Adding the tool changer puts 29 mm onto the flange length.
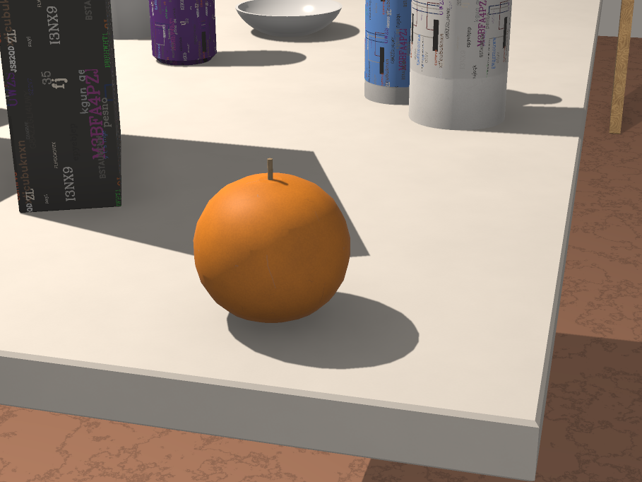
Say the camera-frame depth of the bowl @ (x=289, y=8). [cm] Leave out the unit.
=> 121.2
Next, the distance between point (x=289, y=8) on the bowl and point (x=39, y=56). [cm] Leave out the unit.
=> 60.7
